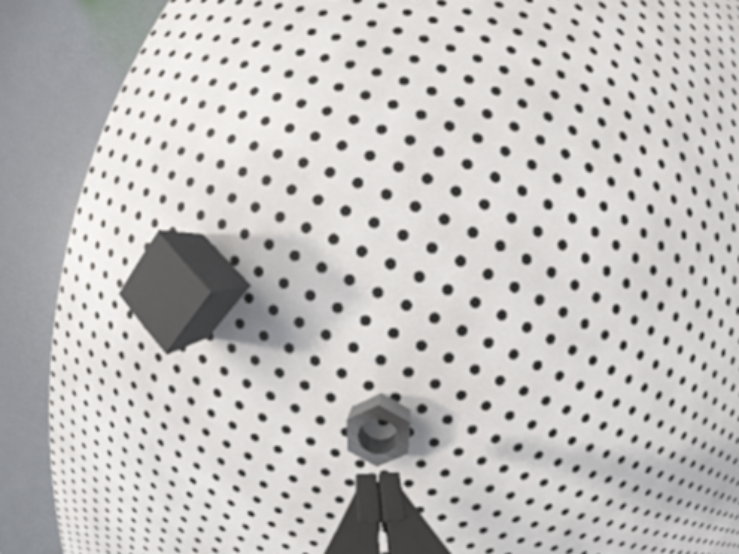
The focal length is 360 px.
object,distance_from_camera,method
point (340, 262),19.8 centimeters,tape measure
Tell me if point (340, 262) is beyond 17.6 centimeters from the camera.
yes
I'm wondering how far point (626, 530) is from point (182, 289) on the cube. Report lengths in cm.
about 35.8 centimeters
